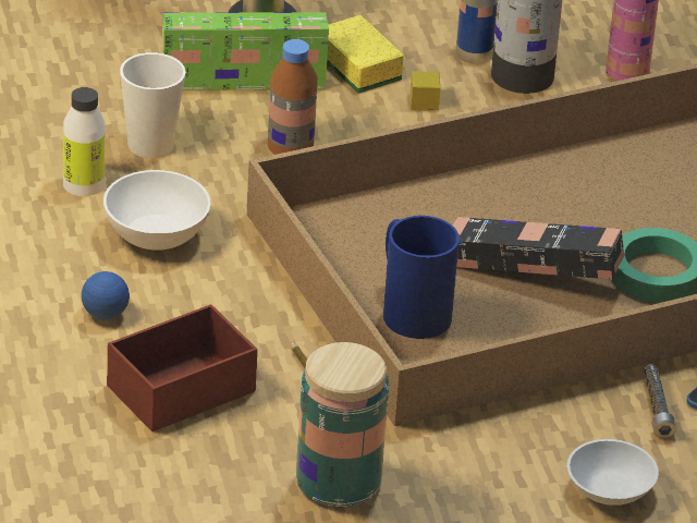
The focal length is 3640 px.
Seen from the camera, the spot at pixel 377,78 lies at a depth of 14.2 feet.
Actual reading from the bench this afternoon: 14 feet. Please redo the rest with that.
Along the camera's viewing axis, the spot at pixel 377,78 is 14 feet out.
